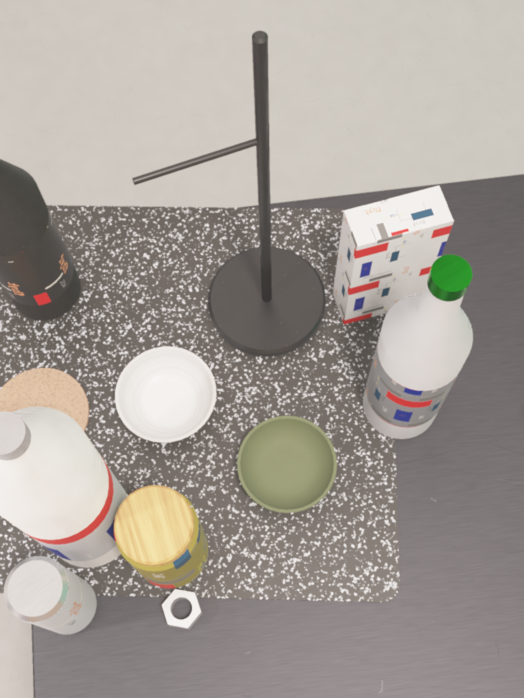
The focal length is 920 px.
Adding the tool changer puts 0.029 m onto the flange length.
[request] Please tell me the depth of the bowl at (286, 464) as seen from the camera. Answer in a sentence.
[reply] It's 0.916 m away.
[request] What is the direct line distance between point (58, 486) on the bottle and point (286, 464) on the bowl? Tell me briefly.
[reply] Close to 0.309 m.
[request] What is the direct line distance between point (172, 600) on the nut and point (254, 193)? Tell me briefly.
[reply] 1.269 m
